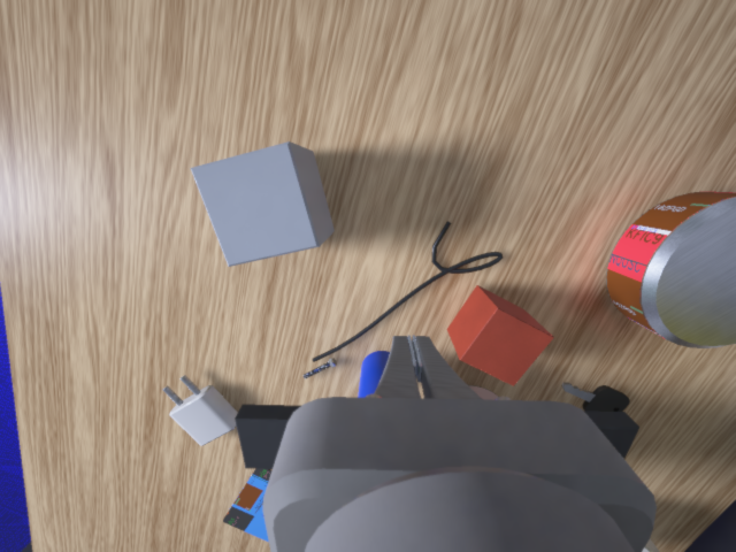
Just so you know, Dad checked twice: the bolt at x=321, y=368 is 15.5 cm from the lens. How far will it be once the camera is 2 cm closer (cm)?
13.5 cm
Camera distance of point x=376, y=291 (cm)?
14.4 cm
